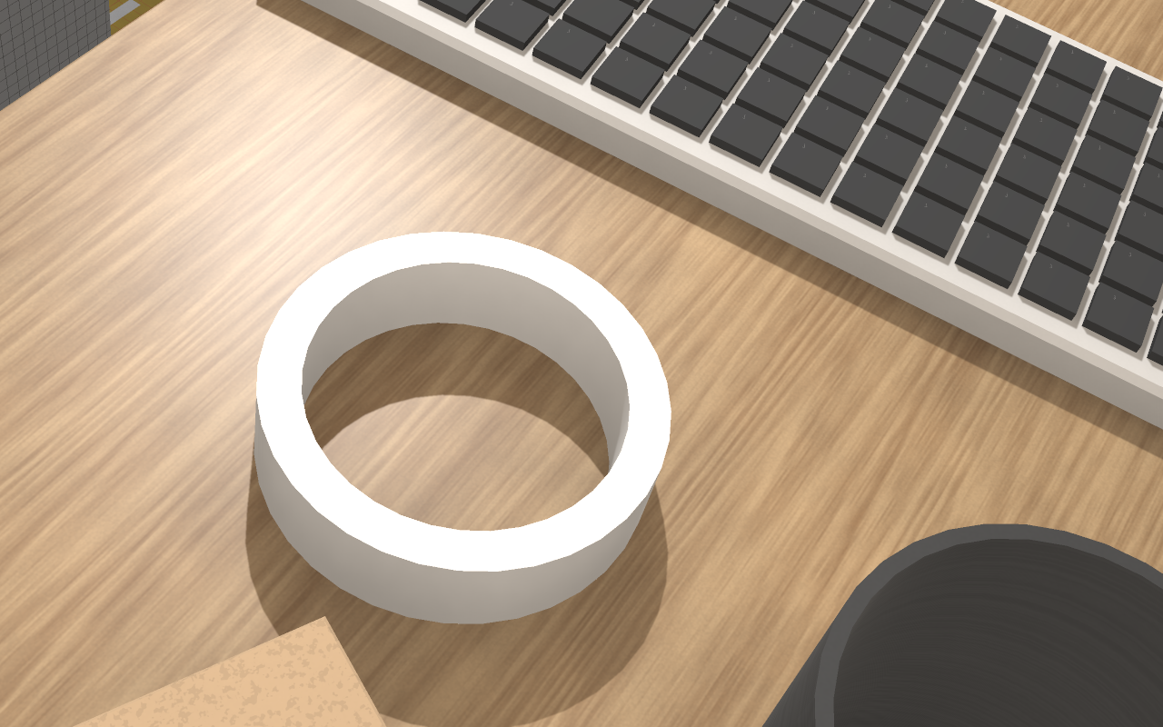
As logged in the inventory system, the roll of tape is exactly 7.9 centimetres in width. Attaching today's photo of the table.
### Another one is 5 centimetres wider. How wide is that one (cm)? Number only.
12.9

